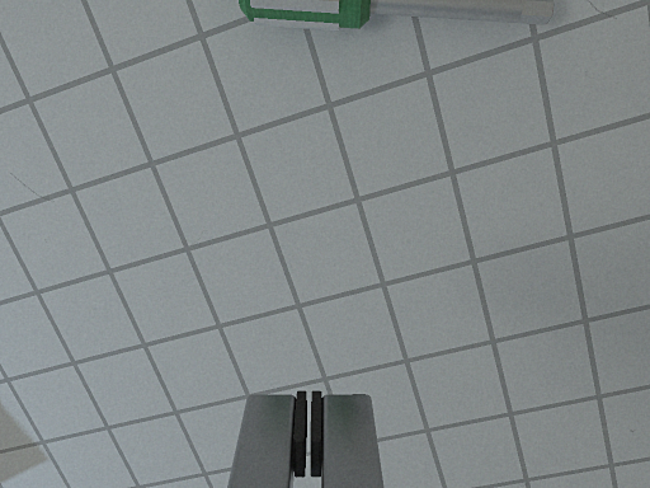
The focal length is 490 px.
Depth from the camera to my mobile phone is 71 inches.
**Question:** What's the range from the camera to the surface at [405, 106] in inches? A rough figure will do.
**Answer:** About 7 inches.

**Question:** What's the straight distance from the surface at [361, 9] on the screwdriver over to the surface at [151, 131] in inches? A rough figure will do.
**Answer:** 4 inches or so.

